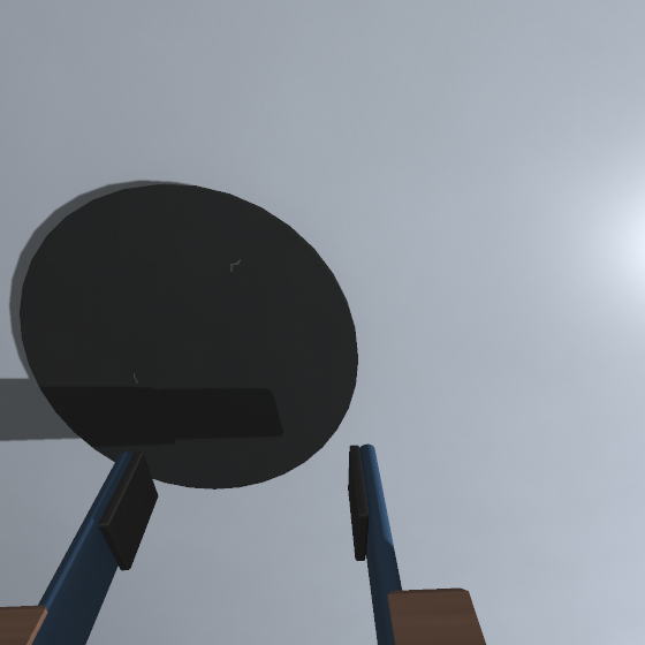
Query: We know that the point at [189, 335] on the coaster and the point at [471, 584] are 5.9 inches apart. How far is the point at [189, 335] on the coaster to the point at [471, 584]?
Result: I get 5.9 inches.
